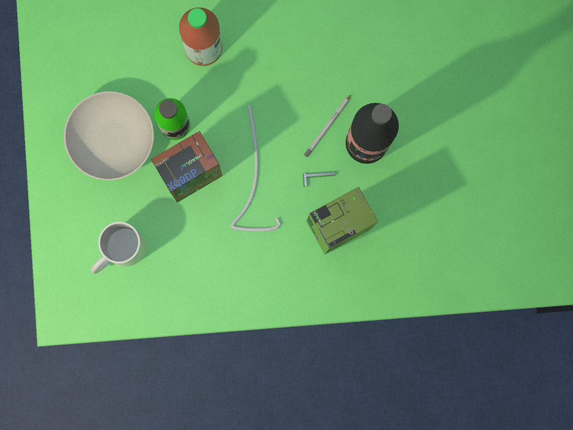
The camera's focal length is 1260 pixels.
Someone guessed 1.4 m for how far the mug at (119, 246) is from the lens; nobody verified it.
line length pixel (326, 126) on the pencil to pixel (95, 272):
0.5 m
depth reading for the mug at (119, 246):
2.2 m
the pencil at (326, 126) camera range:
2.3 m
